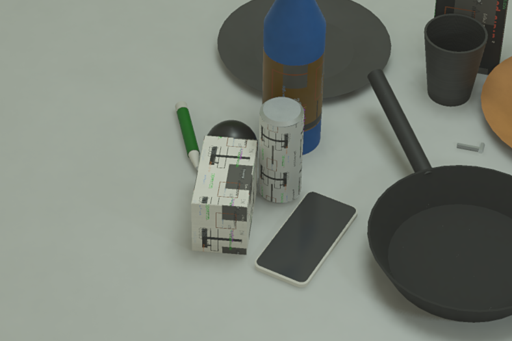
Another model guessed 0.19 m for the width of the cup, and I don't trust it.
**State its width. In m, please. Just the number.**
0.07

